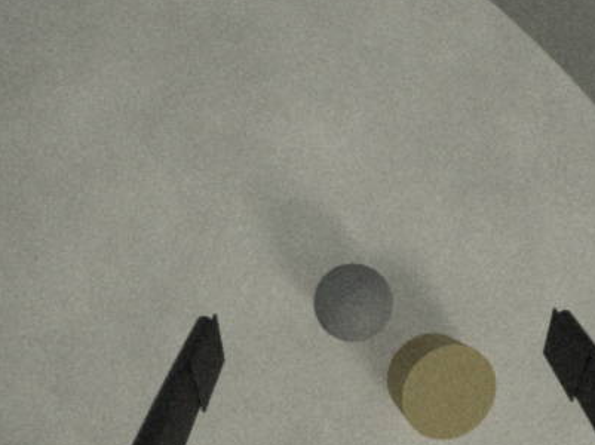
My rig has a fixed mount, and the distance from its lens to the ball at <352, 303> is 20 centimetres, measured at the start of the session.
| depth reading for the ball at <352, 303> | 20 centimetres |
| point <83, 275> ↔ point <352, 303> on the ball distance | 15 centimetres |
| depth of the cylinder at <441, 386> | 20 centimetres |
